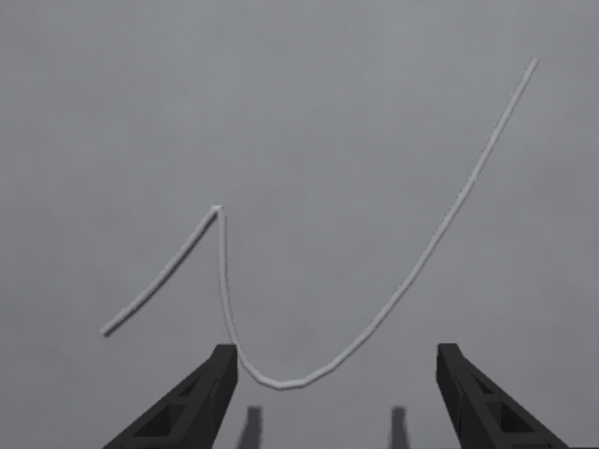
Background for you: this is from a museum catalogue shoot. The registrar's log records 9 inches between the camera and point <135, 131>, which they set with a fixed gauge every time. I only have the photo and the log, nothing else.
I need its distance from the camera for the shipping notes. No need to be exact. 9 inches
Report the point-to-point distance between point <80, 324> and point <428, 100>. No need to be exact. 9 inches
